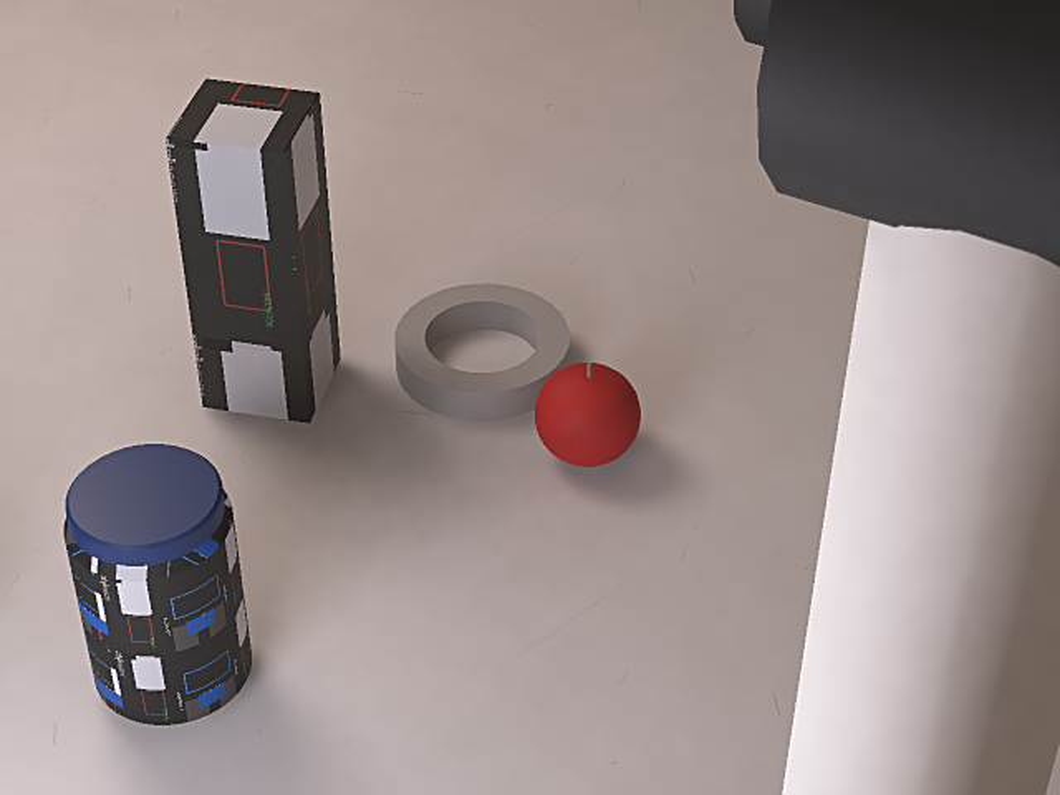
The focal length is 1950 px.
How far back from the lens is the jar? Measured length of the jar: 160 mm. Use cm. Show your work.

Physical span ≈ 16.0 cm (from the question)
Opposite edges: (132, 446), (190, 721)
Span in pixels = sqrt((190 - 132)^2 + (721 - 446)^2) = 281 px
Depth = focal length * physical span / span in pixels = 1950 * 16.0 / 281 = 111.0 cm
